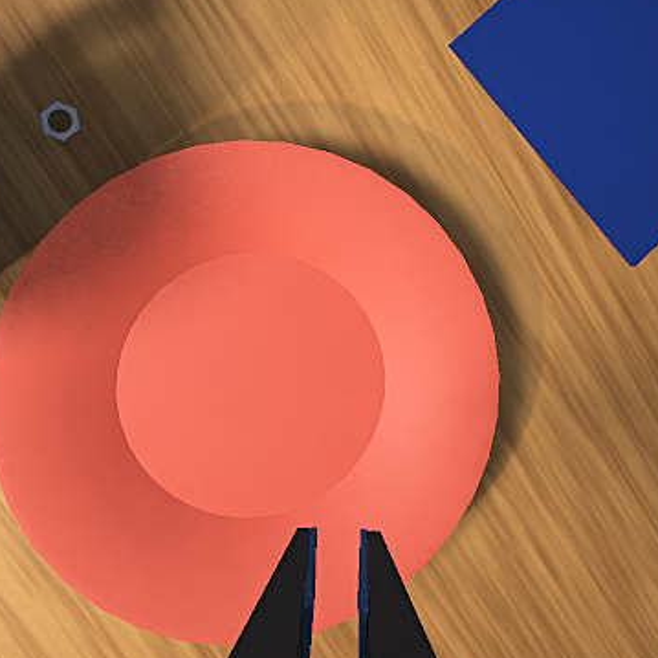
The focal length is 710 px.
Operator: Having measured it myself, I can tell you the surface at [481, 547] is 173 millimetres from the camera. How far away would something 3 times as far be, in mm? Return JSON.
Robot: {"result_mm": 519}
